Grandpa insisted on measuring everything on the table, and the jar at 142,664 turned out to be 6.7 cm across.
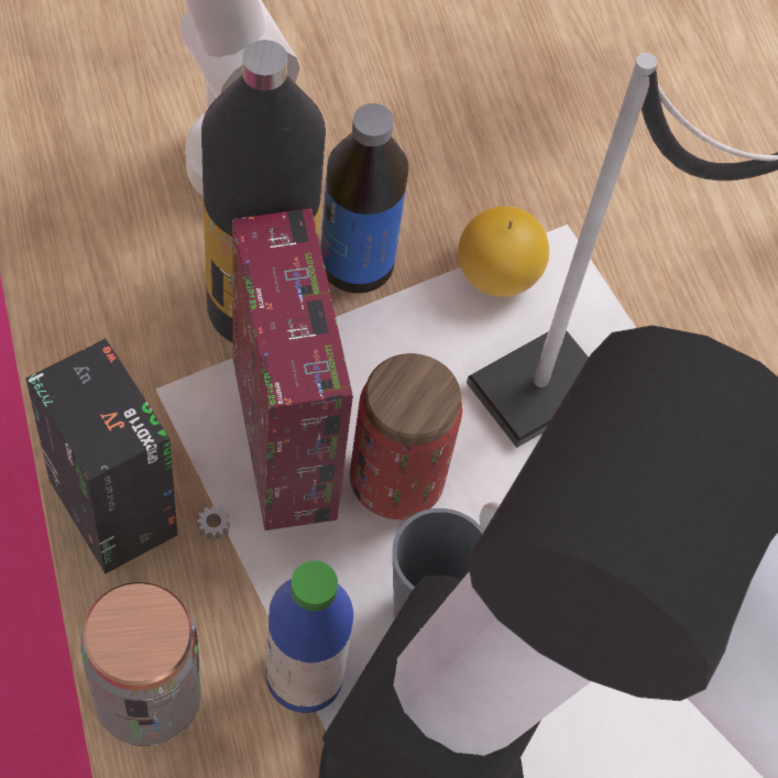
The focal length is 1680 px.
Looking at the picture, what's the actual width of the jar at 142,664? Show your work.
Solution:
True size = 6.7 cm (as stated)
Answer: 6.7 cm
